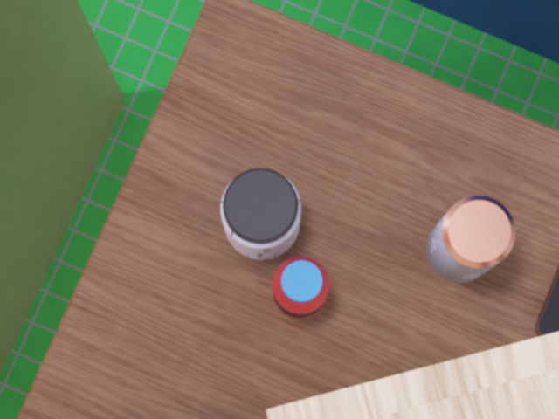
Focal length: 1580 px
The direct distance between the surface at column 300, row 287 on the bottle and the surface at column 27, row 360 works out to 1.03 m.
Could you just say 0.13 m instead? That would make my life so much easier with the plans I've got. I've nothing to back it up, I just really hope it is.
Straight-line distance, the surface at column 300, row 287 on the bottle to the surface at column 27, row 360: 1.03 m.
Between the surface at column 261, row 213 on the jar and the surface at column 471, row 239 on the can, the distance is 0.15 m.
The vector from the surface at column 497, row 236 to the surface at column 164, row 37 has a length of 1.11 m.
